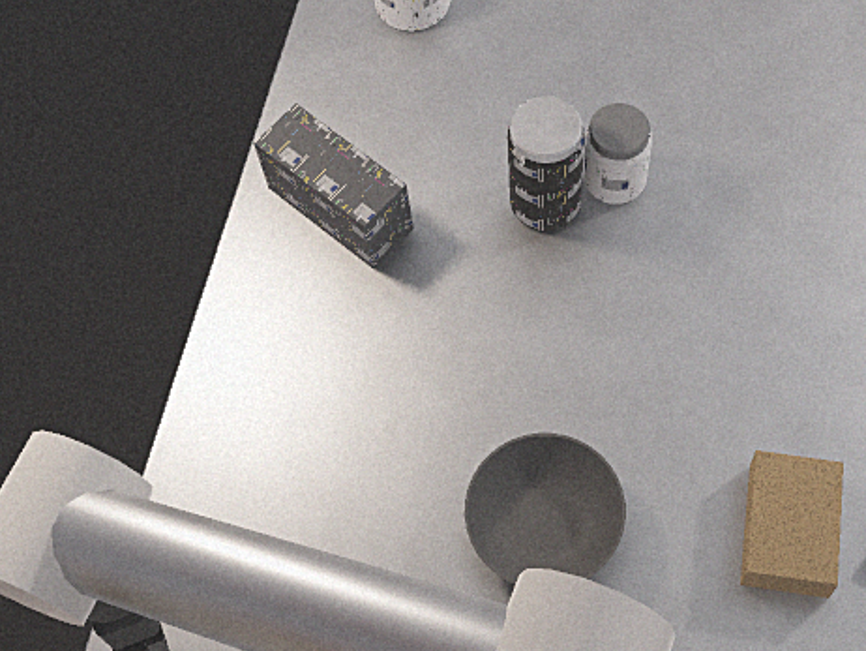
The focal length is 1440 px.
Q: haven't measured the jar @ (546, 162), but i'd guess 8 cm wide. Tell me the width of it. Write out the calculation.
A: Depth ≈ 140.3 cm
Opposite edges: (508, 163), (582, 163)
Size in the image = 582 - 508 = 74 px
True size = depth × size in the image / focal length = 140.3 × 74 / 1440 = 7.2 cm
